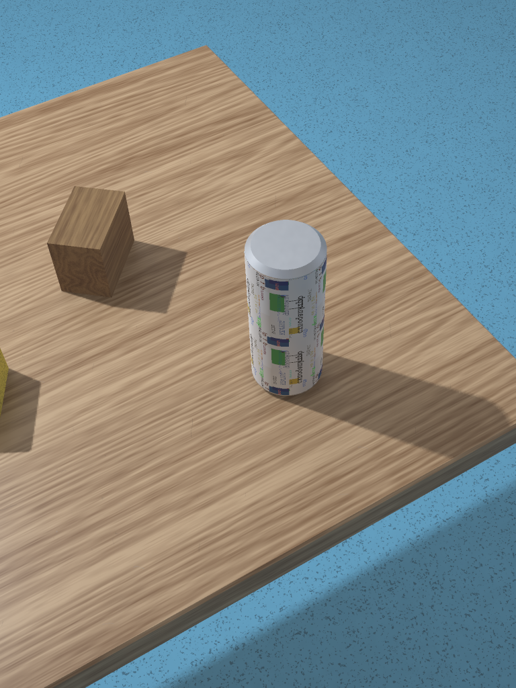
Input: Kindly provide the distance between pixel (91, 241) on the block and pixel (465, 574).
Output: About 90.8cm, straight-line.
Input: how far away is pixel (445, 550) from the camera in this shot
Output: That's 136.9cm.
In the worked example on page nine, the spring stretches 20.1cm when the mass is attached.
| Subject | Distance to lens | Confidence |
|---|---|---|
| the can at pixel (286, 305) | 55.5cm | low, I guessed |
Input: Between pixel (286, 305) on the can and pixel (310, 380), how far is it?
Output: It comes to 9.3cm.
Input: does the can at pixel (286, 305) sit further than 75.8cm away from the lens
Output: No.
